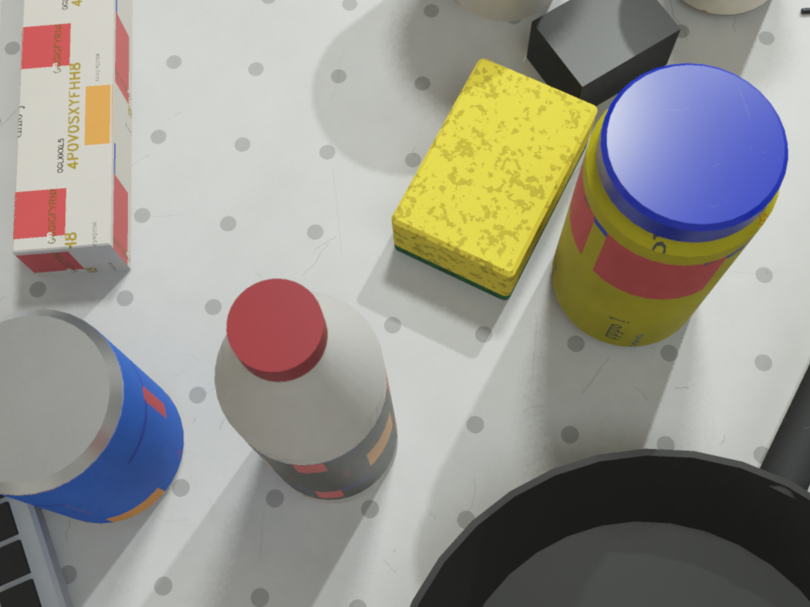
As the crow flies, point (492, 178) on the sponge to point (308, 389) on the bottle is 20 cm.
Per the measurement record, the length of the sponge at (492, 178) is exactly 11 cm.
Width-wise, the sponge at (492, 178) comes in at 7 cm.
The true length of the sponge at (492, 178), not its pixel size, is 11 cm.
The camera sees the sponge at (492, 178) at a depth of 52 cm.
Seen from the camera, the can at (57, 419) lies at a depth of 41 cm.
